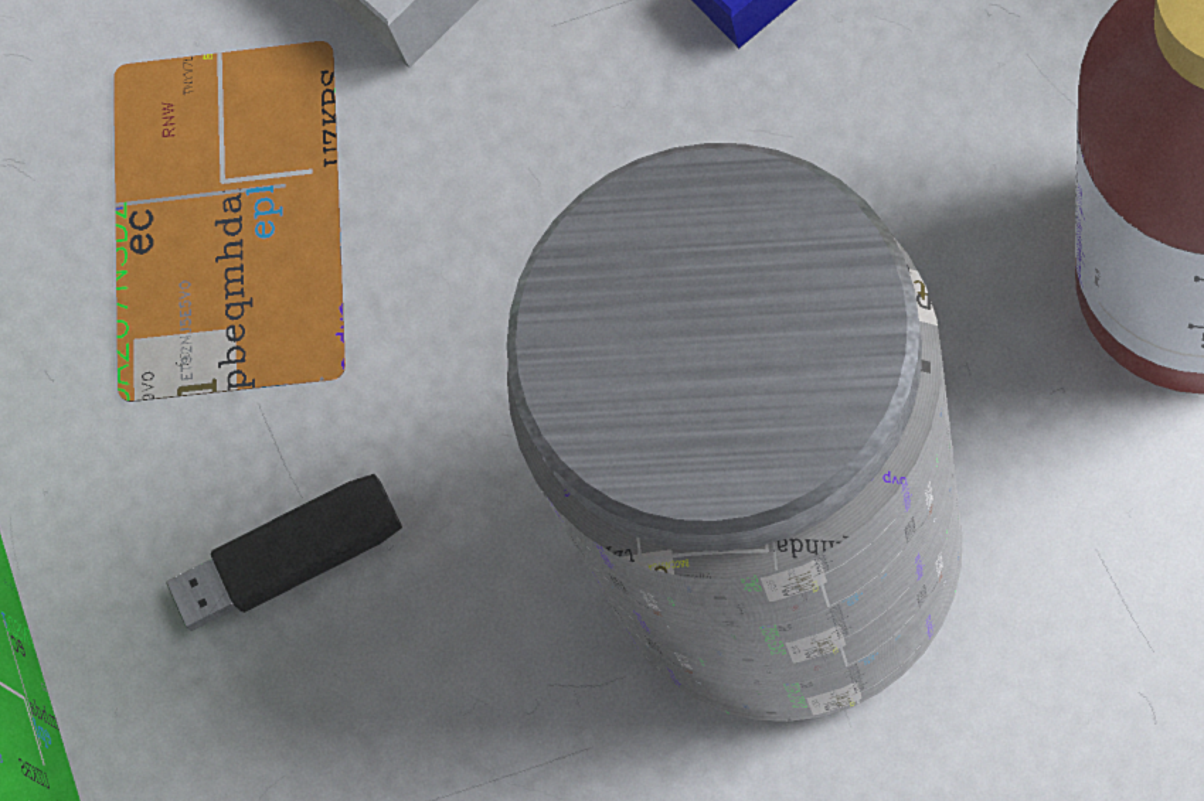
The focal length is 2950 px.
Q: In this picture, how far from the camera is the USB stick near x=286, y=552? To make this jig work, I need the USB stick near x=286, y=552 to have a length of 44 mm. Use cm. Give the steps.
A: True span ≈ 5.3 cm
Edge pixels: (177, 607), (388, 500)
Span in pixels = √((388 − 177)² + (607 − 500)²) = 237 px
Depth = focal length × true span / span in pixels = 2950 × 5.3 / 237 = 66.0 cm
